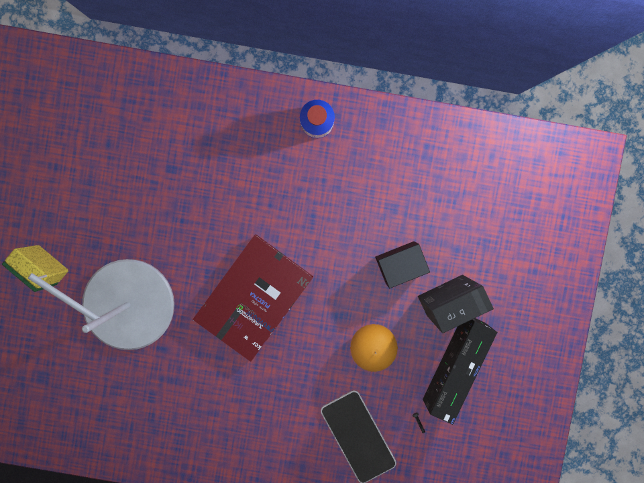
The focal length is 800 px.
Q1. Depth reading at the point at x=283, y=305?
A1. Maybe 1341 mm.

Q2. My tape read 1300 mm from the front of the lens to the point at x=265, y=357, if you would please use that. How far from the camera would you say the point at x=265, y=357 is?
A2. 1300 mm.

